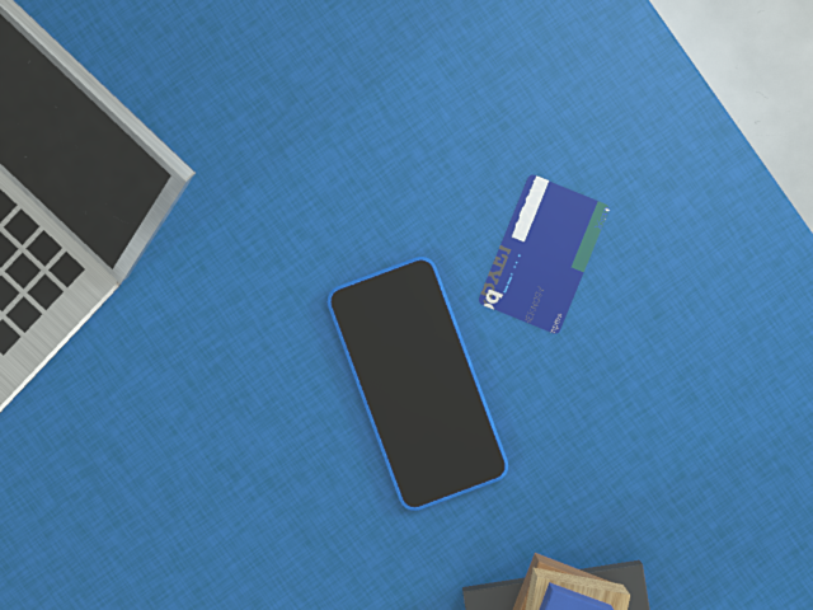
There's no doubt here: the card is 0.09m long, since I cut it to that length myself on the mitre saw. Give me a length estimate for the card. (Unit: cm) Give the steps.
Physical size = 9.0 cm, as given
There's nothing to calculate: the length is 9.0 cm.
